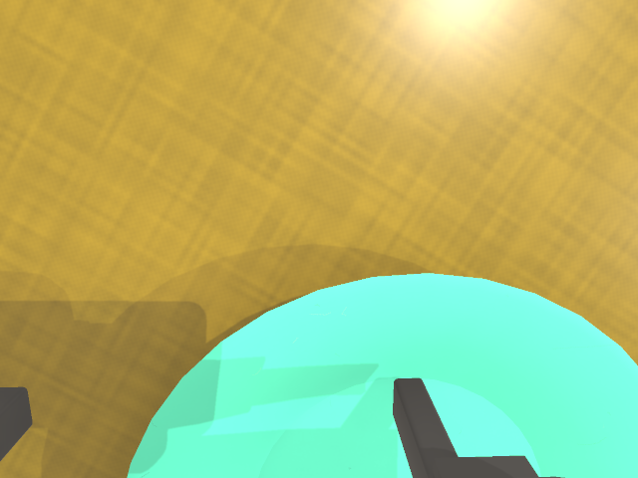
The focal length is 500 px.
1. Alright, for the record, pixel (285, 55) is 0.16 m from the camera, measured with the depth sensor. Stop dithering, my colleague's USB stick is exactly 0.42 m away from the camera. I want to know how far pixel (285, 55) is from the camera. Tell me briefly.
I'll go with the given 0.16 m.
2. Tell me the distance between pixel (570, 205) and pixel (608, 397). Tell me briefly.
I get 0.066 m.
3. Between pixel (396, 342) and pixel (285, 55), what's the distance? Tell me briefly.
I get 0.101 m.
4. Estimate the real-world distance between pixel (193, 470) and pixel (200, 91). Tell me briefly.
Straight line: 0.127 m.
